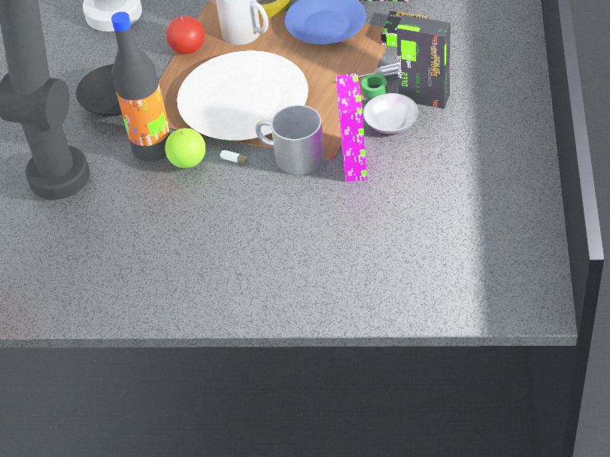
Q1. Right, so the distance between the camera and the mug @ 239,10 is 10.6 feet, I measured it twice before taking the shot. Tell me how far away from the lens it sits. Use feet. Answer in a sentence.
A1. It's 10.6 feet.

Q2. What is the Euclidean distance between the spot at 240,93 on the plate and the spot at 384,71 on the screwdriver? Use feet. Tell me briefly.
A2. Straight line: 1.2 feet.

